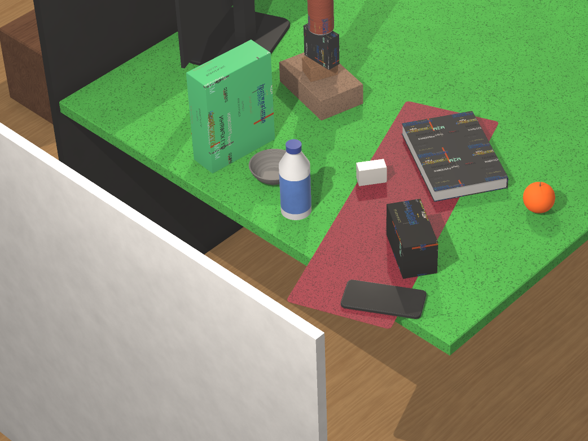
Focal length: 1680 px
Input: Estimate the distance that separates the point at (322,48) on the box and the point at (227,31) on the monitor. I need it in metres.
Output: approx. 0.34 m
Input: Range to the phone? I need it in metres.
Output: approx. 3.06 m
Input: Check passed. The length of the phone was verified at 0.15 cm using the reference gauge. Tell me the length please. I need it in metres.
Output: I think there's been a mix-up: it looks like 0.15 m, not 0.15 cm.
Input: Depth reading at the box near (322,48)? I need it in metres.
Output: approx. 3.43 m
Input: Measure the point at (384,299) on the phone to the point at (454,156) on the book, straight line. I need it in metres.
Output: approx. 0.42 m
